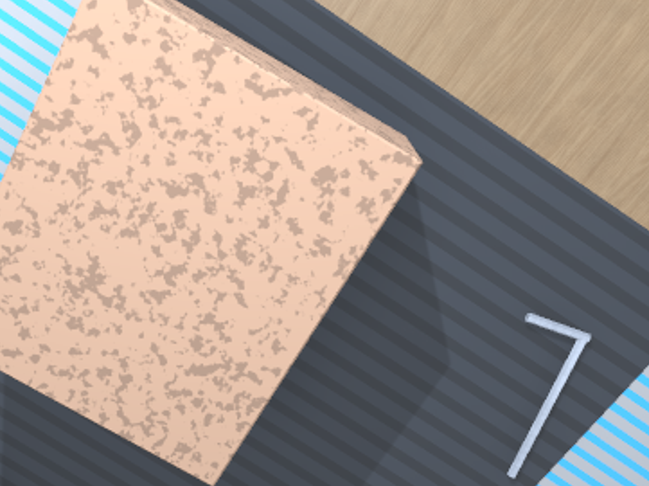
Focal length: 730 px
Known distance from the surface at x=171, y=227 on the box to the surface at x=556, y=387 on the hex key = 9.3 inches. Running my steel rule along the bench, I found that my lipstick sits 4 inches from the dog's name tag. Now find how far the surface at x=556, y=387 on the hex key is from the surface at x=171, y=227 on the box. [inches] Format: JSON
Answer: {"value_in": 9.3}
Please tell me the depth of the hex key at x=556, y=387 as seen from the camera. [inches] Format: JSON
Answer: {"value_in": 16.3}
